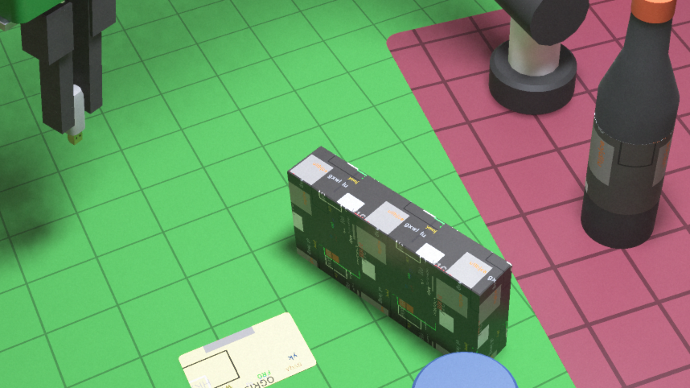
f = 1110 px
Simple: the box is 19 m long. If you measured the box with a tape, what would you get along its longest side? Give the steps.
19 m can't be right, so I'll go by the picture.
Distance from the camera ~ 80.8 cm
Edge pixels: (290, 192), (507, 327)
Size in pixels = sqrt((507 - 290)**2 + (327 - 192)**2) = 256 px
Physical size = distance from the camera * size in pixels / focal length = 80.8 * 256 / 1110 = 18.6 cm
